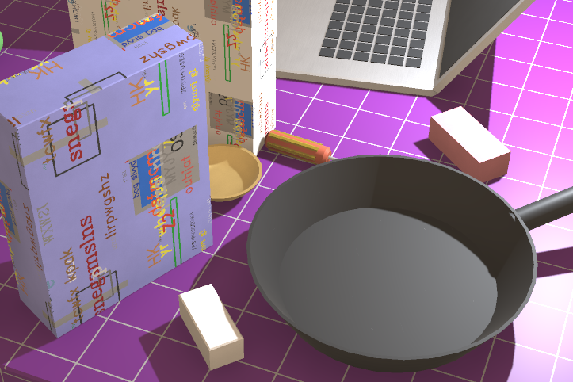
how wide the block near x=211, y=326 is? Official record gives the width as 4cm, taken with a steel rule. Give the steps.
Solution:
Actual size: about 4.0 cm (as stated)
So the width is 4.0 cm.
